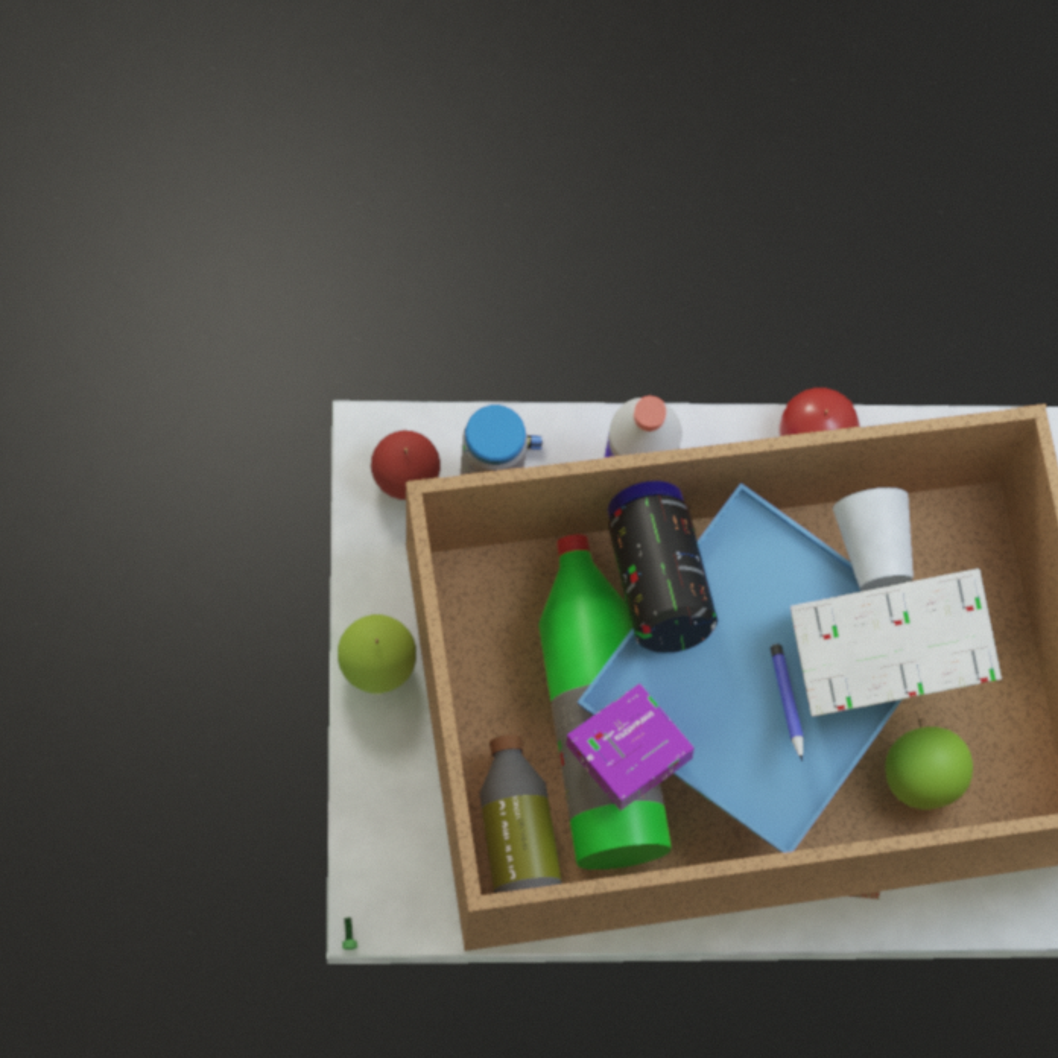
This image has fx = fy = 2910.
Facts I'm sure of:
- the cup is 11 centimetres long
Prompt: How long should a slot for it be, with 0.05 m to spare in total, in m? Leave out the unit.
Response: 0.16

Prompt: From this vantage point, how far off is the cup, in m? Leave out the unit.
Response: 3.32

